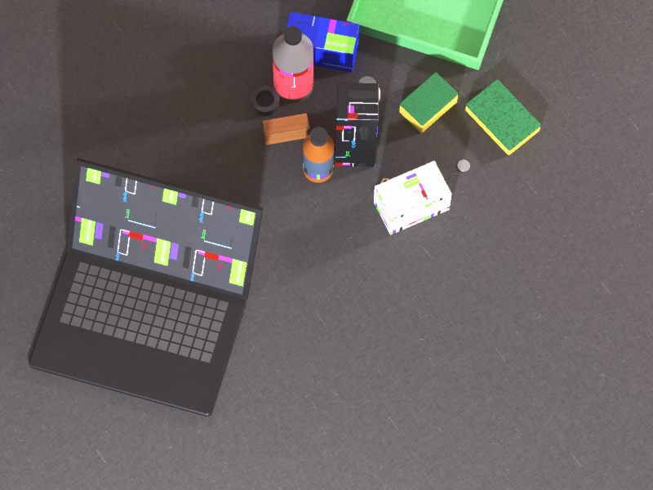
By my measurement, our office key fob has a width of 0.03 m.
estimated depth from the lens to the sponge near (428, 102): 4.16 m
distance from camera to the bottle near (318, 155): 4.04 m
